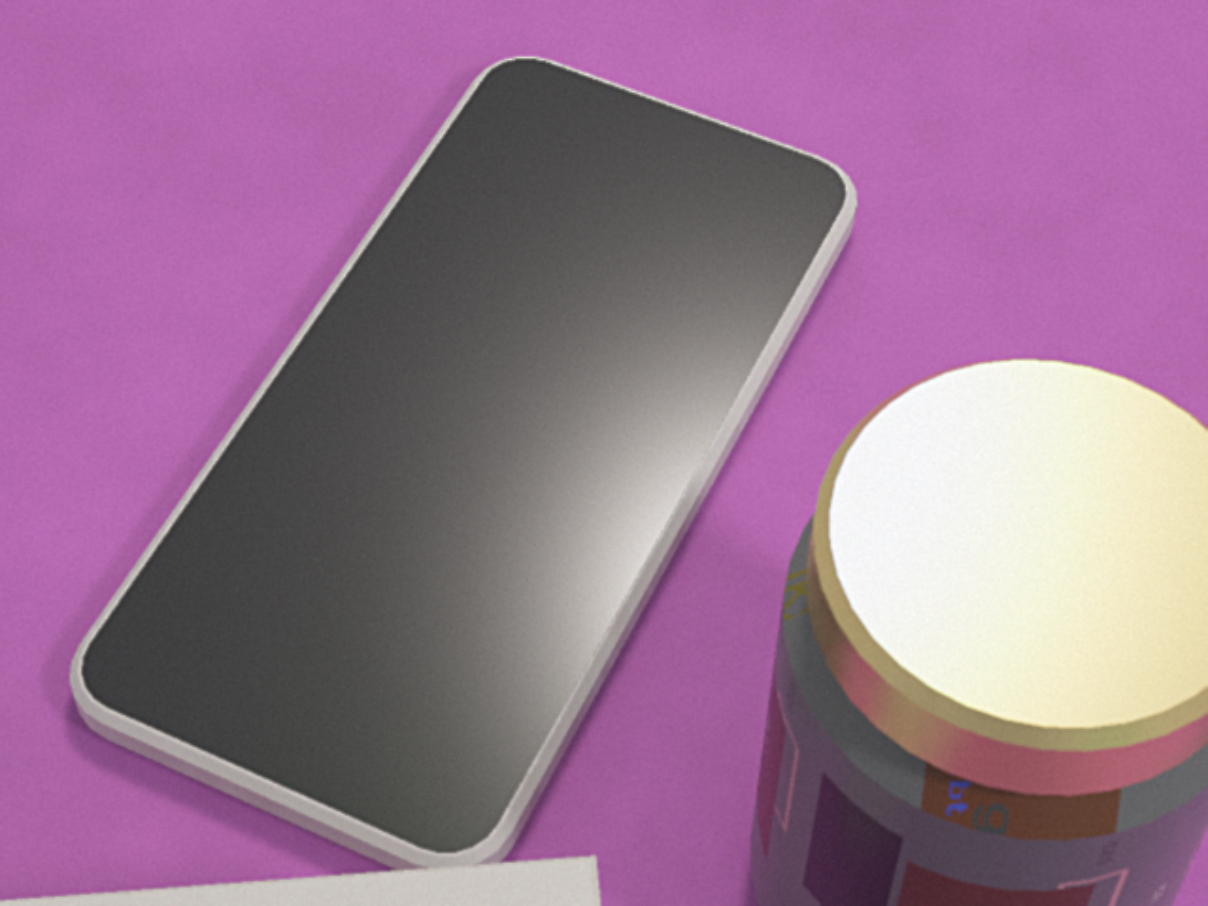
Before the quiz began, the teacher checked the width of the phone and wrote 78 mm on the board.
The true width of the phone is 78 mm.
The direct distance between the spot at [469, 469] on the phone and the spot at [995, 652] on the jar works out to 142 mm.
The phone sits 425 mm from the camera.
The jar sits 303 mm from the camera.
